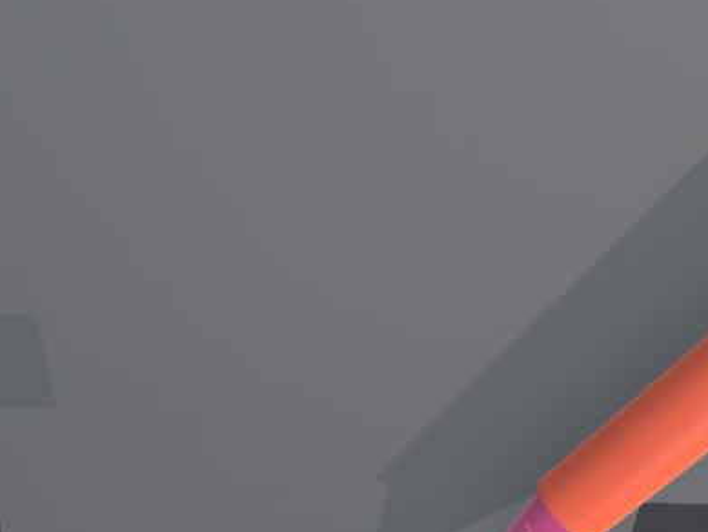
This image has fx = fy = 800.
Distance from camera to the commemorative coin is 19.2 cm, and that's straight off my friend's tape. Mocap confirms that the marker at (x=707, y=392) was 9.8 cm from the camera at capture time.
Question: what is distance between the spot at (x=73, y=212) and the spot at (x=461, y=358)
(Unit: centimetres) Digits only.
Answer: 5.1

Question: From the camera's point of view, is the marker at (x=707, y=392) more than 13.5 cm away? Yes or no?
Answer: no

